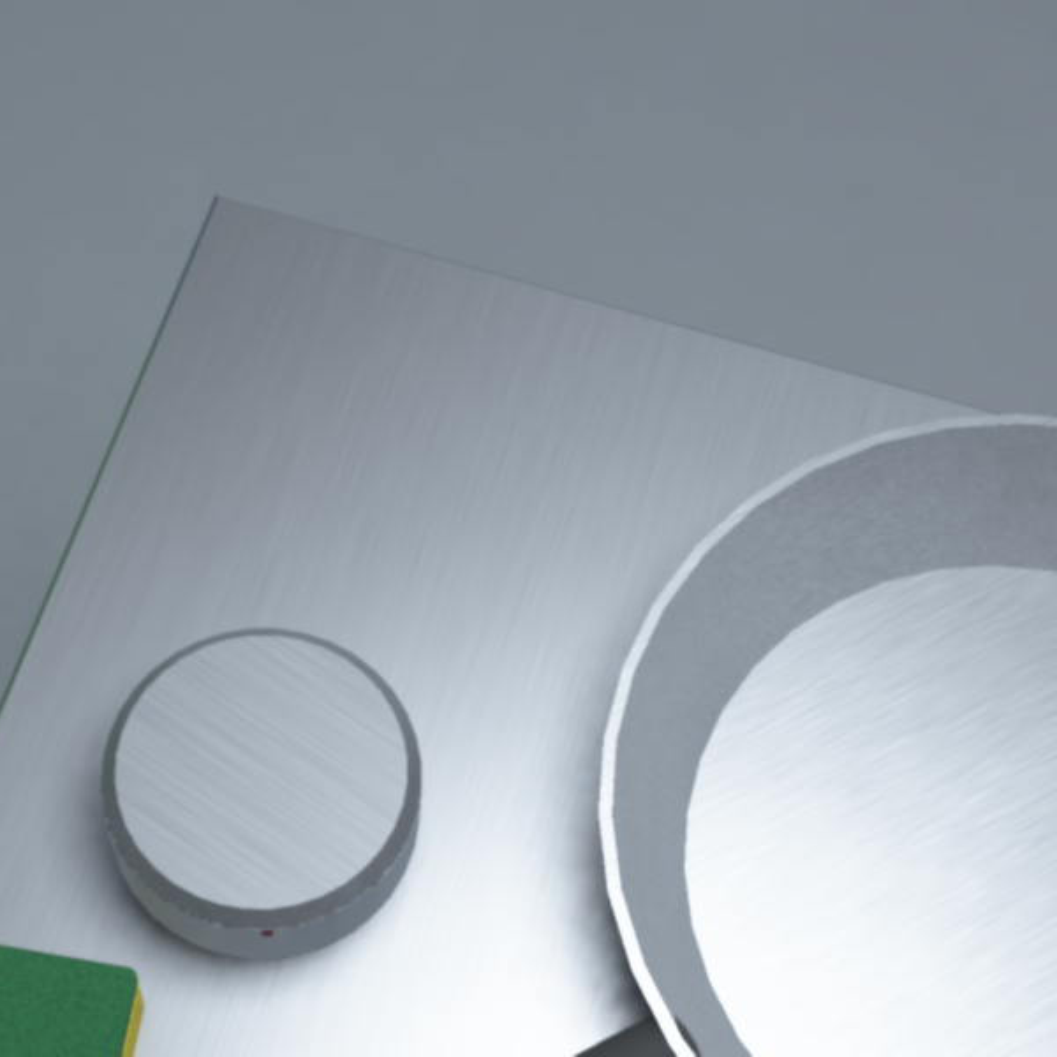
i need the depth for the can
66.3 cm
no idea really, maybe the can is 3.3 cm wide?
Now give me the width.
8.3 cm
